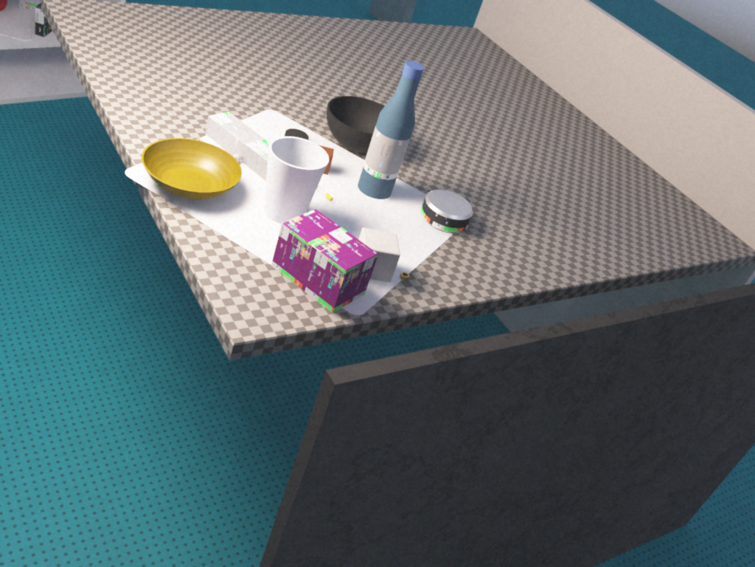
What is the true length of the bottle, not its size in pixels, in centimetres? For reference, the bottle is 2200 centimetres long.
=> I think there's been a mix-up: it looks like 23.6 centimetres, not 2200 centimetres.
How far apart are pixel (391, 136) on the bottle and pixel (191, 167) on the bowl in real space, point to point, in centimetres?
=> Roughly 32 centimetres in a straight line.
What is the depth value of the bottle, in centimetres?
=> Roughly 129.1 centimetres.
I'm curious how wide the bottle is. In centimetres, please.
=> About 5.9 centimetres.
